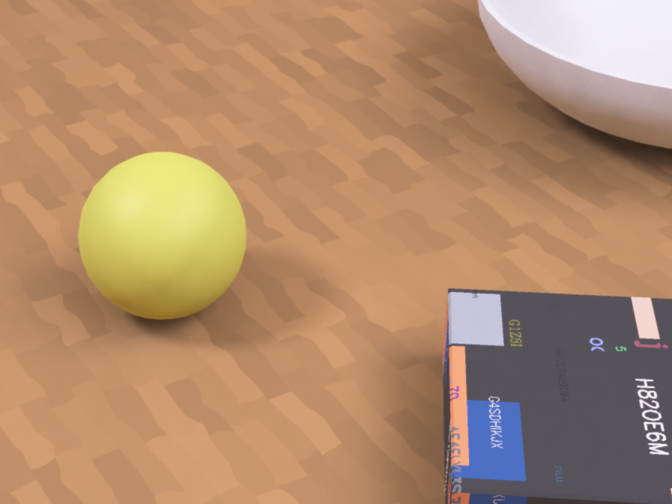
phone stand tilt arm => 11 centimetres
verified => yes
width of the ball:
5.5 centimetres
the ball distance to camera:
43.5 centimetres
